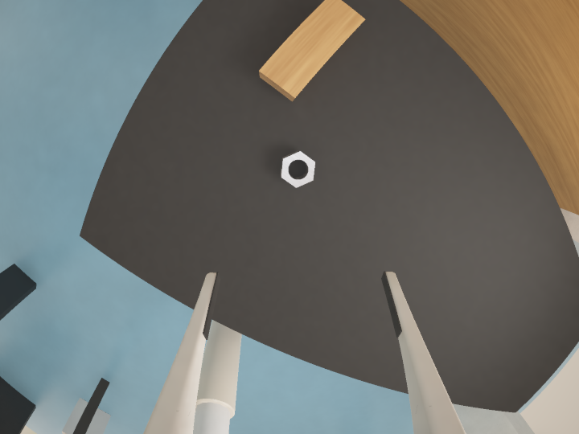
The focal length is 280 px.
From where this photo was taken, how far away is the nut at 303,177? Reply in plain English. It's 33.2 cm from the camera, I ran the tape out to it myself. 33.2 cm.
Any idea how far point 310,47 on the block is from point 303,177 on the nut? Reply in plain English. Straight line: 15.5 cm.
